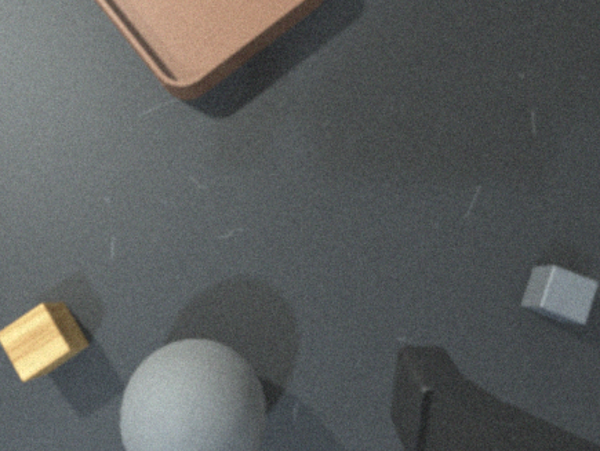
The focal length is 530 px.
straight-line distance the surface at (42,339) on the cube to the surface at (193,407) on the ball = 7.9 cm.
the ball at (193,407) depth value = 18.3 cm.
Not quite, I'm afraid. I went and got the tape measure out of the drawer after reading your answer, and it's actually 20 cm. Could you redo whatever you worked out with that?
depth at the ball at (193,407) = 20 cm.
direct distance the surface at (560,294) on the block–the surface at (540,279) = 1.2 cm.
